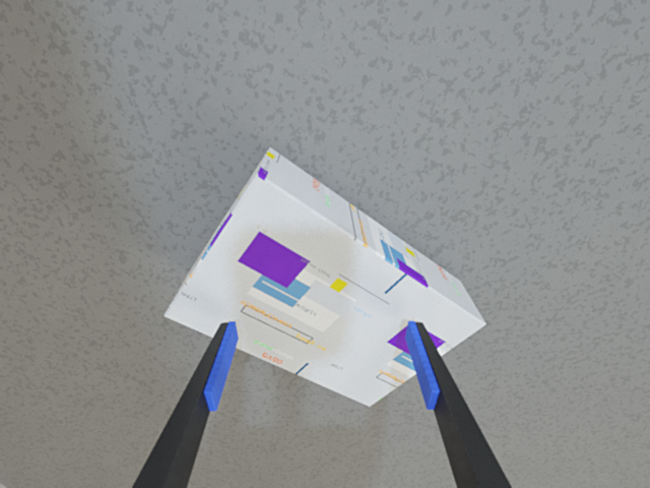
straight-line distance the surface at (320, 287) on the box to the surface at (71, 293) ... 134 mm
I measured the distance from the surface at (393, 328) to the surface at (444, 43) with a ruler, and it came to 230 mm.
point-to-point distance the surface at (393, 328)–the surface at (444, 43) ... 230 mm
